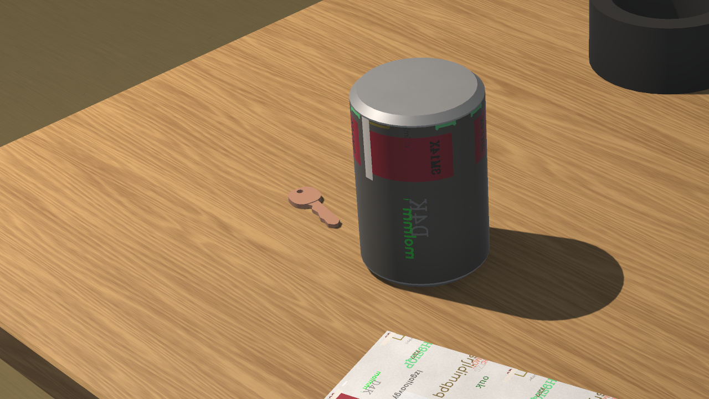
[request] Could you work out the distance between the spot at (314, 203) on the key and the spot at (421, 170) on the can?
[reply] 13.7 centimeters
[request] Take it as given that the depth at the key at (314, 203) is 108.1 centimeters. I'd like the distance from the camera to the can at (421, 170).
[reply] 95.9 centimeters
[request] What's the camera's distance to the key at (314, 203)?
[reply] 108.1 centimeters
